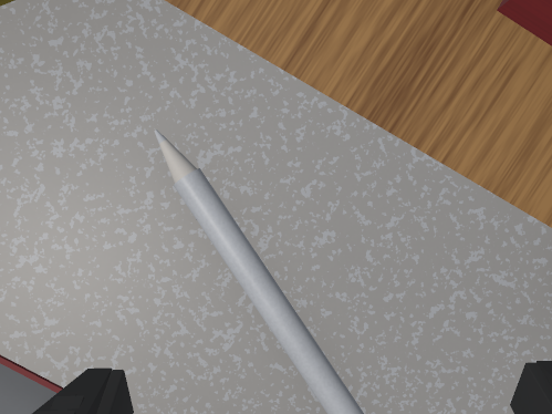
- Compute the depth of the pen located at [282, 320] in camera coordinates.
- 122 millimeters
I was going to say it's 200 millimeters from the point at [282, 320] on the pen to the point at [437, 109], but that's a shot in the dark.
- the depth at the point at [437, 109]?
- 132 millimeters
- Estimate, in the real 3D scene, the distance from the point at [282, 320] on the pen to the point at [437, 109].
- 70 millimeters
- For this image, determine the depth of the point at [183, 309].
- 130 millimeters
